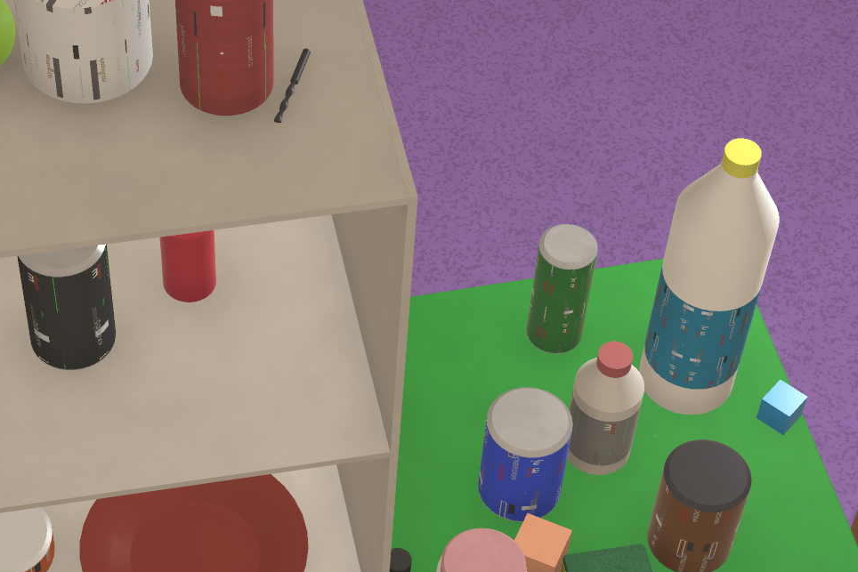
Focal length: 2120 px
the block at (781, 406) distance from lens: 193 cm
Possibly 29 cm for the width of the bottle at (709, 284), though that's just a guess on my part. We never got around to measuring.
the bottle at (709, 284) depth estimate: 181 cm
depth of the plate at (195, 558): 186 cm
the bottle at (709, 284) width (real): 9 cm
